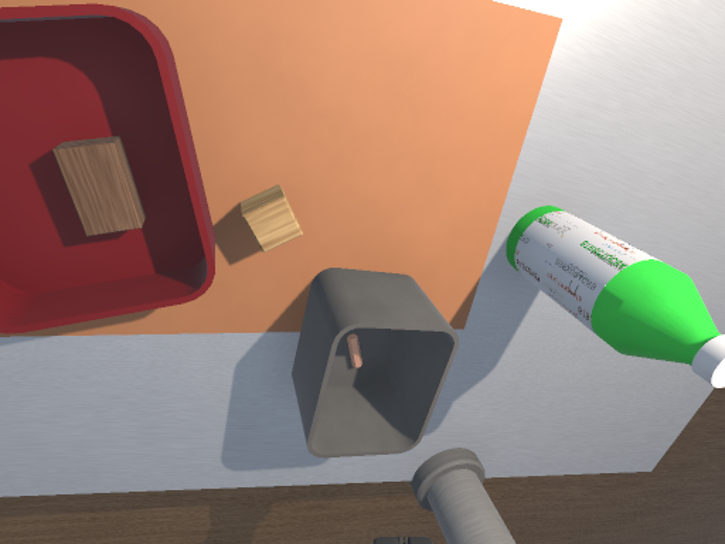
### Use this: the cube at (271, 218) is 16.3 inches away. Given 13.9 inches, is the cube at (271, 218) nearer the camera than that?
No.

